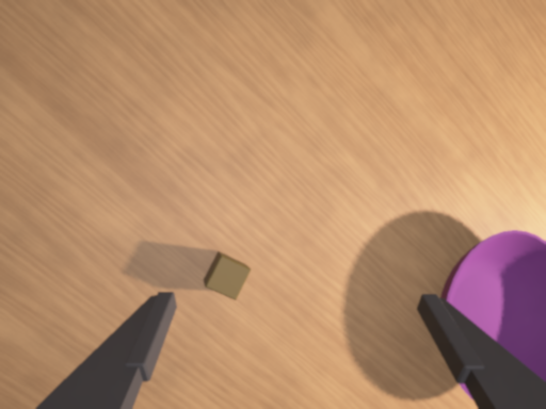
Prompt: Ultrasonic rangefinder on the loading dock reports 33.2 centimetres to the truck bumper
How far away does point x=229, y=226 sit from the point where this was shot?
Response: 24.8 centimetres

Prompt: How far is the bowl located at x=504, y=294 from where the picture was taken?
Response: 32.4 centimetres

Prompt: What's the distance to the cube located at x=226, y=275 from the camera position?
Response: 22.1 centimetres

